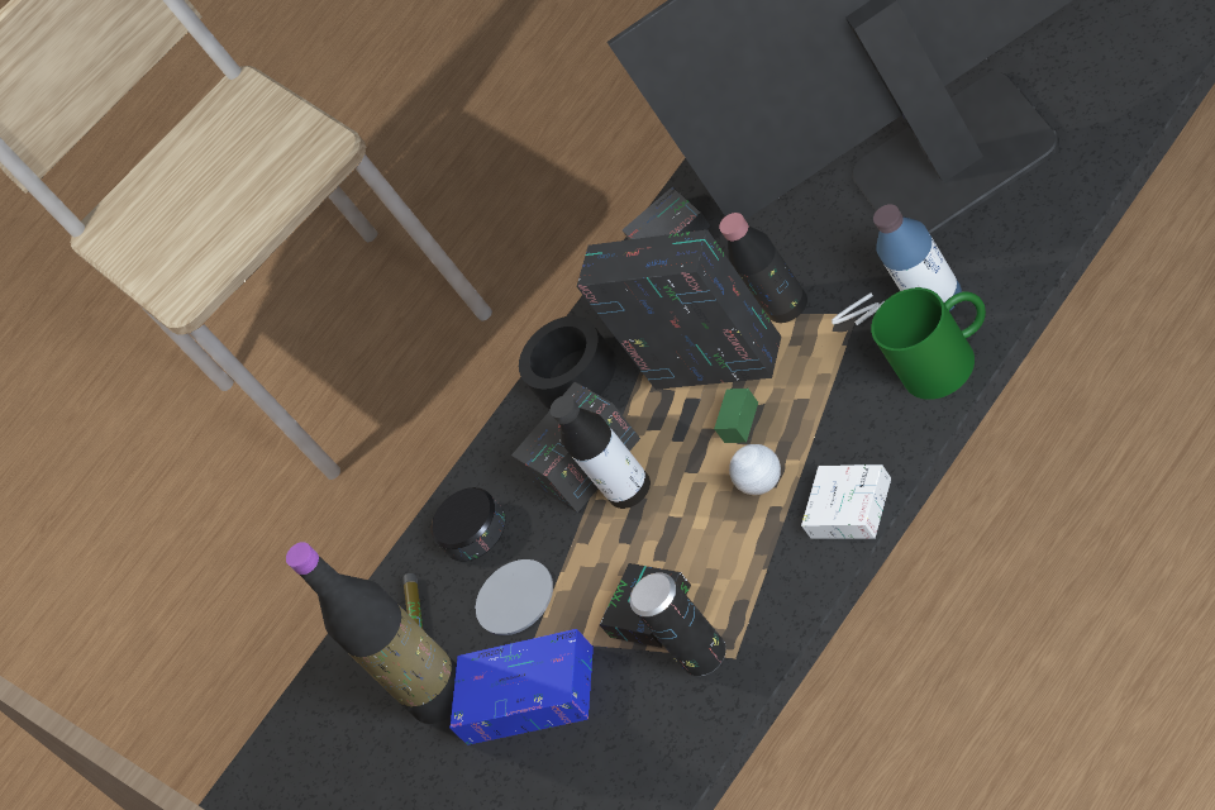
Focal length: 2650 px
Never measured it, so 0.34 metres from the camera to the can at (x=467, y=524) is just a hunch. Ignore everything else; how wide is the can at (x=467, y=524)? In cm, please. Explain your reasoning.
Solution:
Depth ≈ 307.6 cm
Endpoints: (443, 549), (493, 498)
Span in the image = sqrt((493 - 443)^2 + (549 - 498)^2) = 71 px
Real span = depth * span in the image / focal length = 307.6 * 71 / 2650 = 8.2 cm
